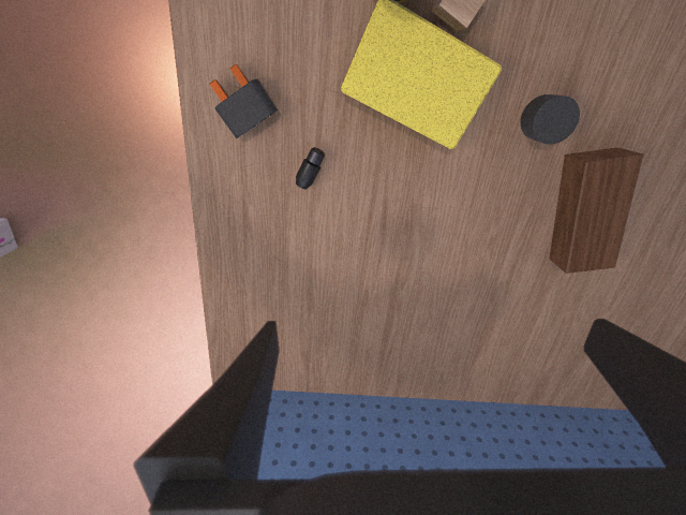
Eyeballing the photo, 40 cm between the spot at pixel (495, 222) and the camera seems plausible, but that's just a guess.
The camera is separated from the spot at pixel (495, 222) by 37 cm.
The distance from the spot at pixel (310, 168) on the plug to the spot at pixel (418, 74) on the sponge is 12 cm.
